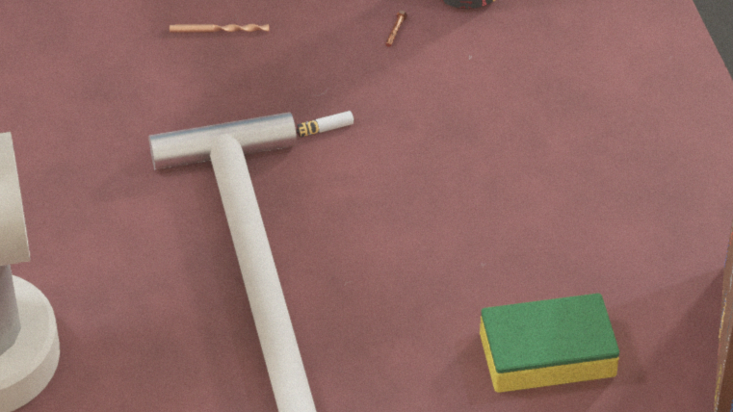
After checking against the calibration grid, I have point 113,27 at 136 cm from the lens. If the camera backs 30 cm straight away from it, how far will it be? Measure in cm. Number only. 166
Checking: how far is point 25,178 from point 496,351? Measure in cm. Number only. 30
